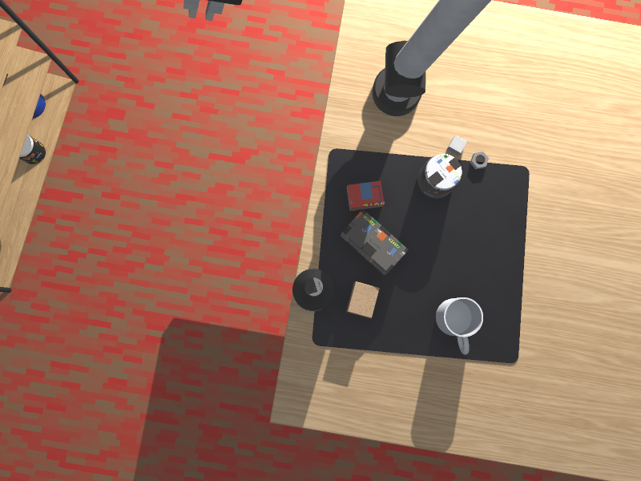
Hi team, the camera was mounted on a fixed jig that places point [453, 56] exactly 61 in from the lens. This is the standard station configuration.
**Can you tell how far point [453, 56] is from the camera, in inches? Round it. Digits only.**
61

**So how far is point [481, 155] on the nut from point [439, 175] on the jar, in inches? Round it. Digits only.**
6

